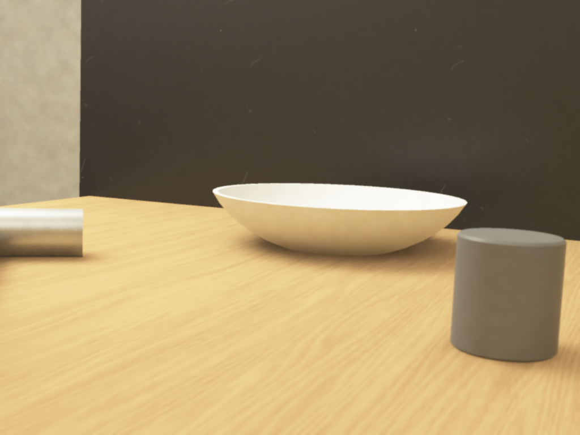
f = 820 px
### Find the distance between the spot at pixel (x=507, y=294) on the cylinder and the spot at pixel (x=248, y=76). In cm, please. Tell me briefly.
About 45.5 cm, straight-line.

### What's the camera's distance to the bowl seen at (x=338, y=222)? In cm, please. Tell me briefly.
45.9 cm.

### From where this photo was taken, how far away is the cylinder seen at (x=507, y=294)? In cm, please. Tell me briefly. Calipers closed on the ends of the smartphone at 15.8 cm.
Somewhere near 28.6 cm.

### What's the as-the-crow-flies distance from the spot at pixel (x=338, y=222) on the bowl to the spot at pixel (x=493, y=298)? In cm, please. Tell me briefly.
That's roughly 17.9 cm.

